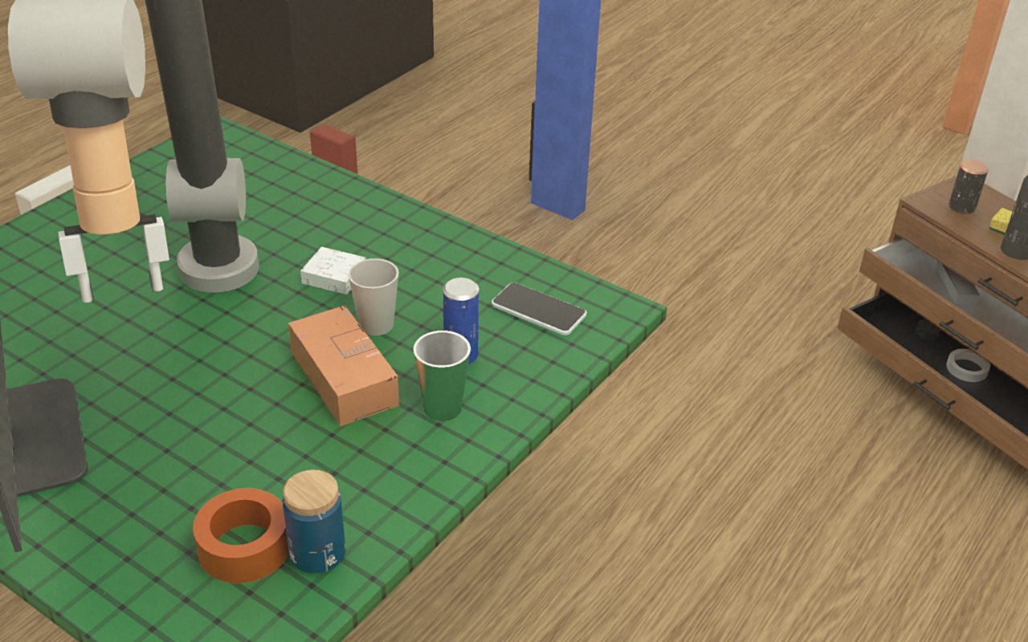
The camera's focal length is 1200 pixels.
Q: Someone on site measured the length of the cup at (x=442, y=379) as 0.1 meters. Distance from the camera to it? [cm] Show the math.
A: True size = 10.0 cm (your figure)
Endpoints: (439, 331), (453, 418)
Size in pixels = √((453 - 439)² + (418 - 331)²) = 88 px
Depth = focal length × true size / size in pixels = 1200 × 10.0 / 88 = 136.4 cm
